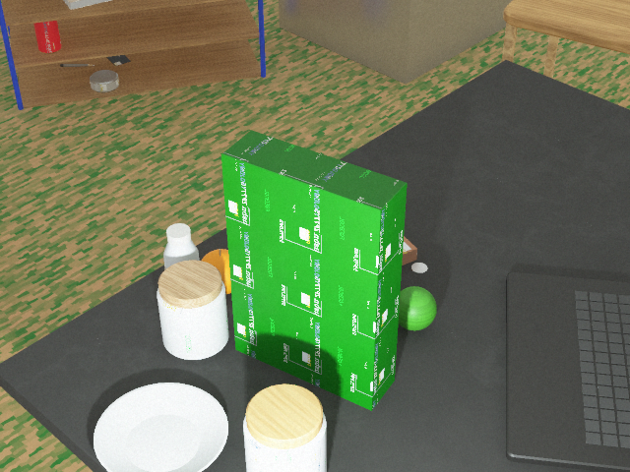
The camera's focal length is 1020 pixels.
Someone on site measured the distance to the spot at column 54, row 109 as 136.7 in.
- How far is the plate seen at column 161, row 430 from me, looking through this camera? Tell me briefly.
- The distance from the camera to the plate seen at column 161, row 430 is 54.2 in.
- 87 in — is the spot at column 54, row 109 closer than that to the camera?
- no
